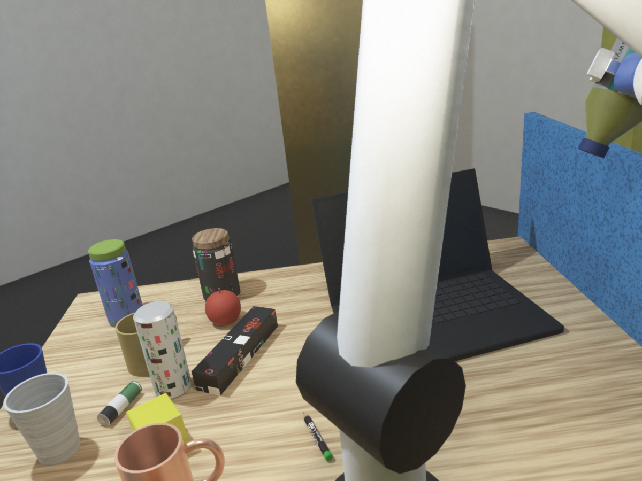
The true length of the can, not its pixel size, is 14 cm.
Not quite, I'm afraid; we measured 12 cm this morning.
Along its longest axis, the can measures 12 cm.
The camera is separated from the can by 61 cm.
